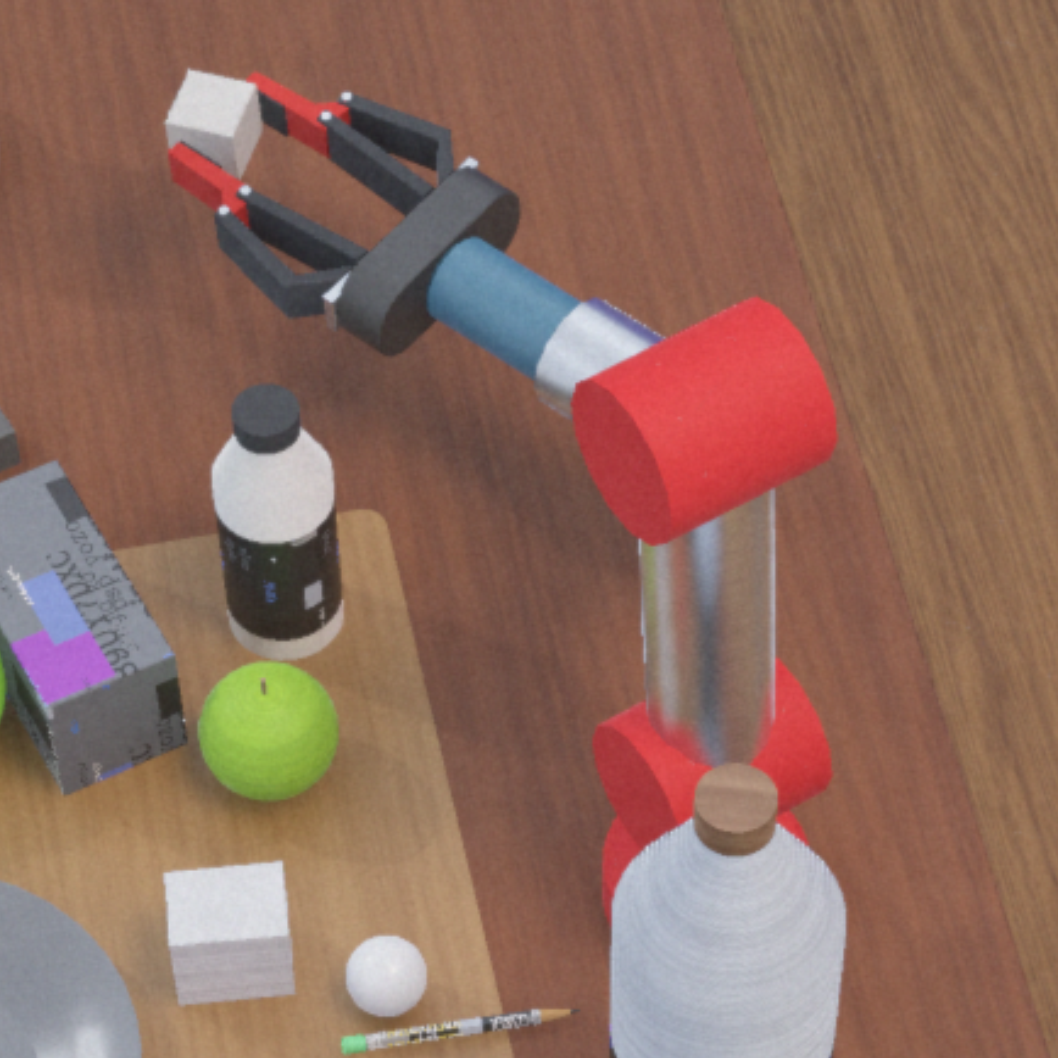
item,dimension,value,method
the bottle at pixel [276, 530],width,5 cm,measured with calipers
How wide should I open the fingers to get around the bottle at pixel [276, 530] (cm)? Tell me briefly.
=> 5 cm
